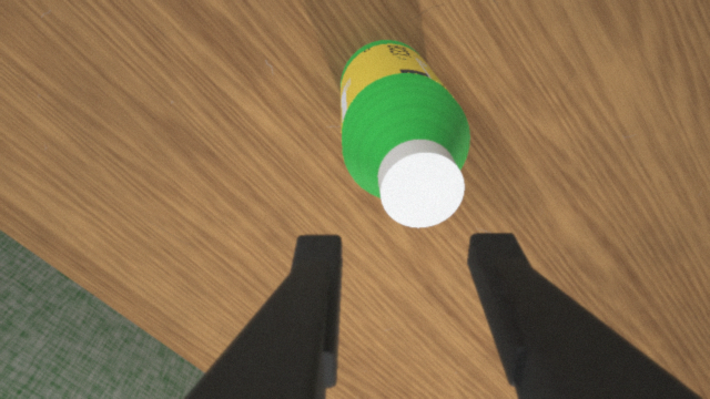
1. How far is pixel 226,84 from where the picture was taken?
About 29.7 cm
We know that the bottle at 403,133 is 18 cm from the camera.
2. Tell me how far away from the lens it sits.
18 cm
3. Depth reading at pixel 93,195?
About 33 cm
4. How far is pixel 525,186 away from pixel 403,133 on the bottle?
About 19 cm
